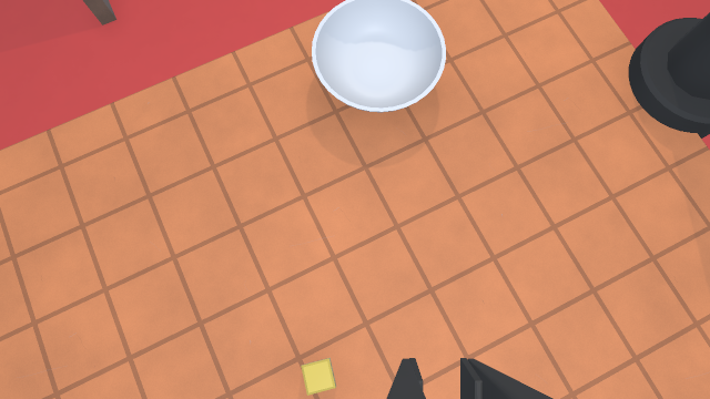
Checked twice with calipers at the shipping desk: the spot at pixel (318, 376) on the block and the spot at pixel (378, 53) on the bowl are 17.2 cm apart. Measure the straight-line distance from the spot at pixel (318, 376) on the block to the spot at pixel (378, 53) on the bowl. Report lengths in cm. 17.2
